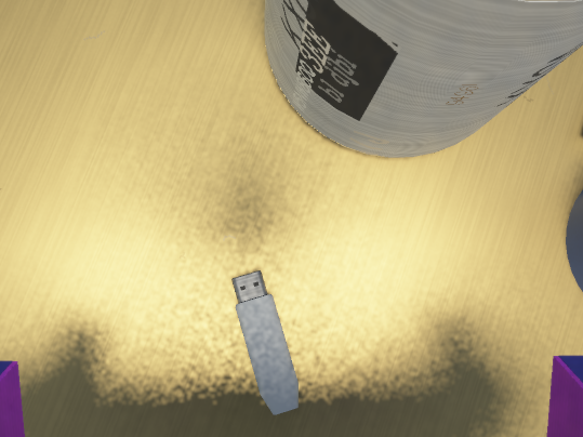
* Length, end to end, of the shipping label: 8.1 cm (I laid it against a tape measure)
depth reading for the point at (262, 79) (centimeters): 21
